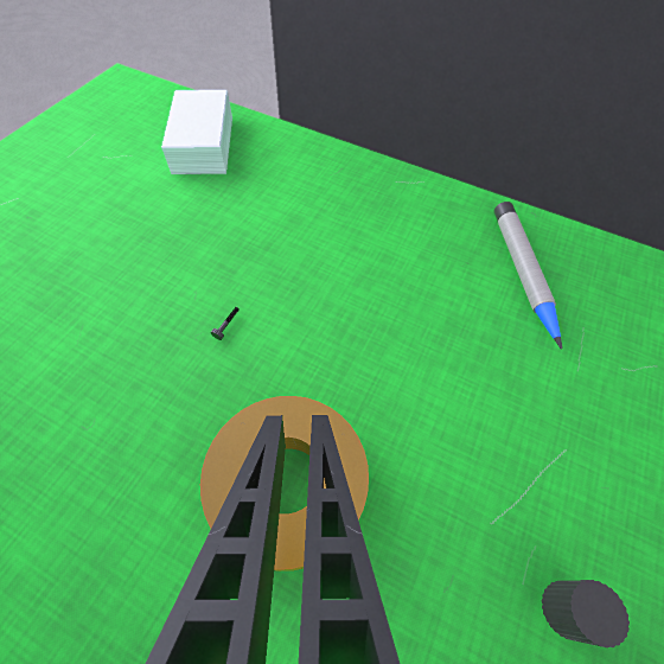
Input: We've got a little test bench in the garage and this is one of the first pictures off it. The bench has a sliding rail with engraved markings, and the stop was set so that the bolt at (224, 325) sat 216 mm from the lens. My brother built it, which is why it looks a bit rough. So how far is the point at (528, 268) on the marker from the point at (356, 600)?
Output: 207 mm
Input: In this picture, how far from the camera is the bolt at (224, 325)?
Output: 216 mm
